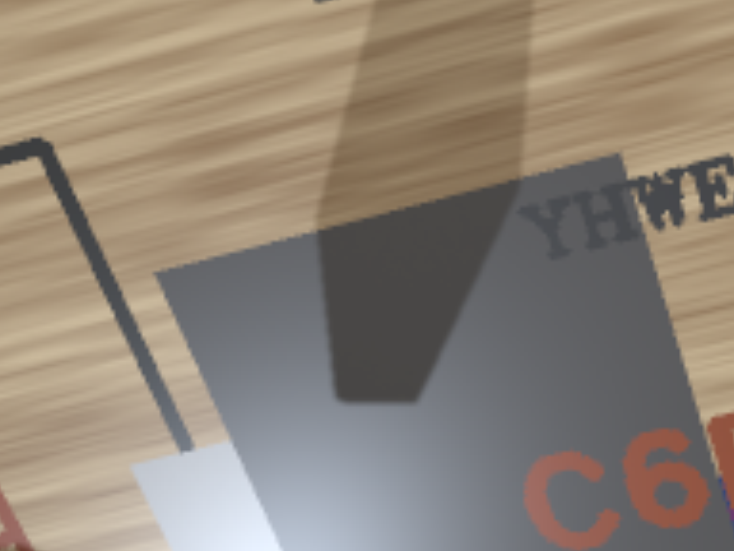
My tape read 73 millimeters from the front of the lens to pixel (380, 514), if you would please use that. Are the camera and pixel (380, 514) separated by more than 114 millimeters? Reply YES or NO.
NO.
